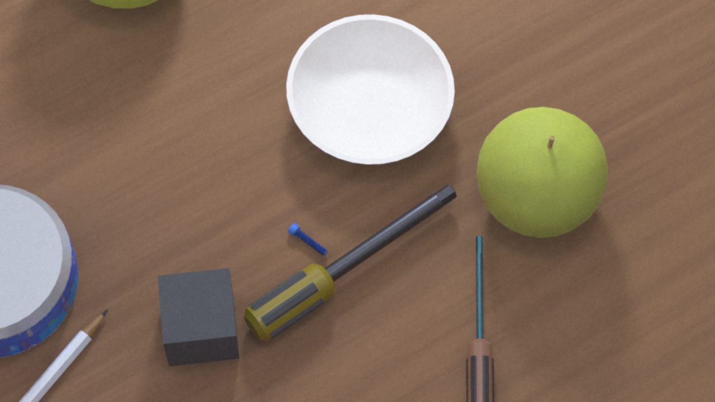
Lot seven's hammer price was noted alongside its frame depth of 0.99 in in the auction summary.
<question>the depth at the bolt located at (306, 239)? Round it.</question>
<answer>35 in.</answer>
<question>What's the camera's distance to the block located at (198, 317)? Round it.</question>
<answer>33 in.</answer>
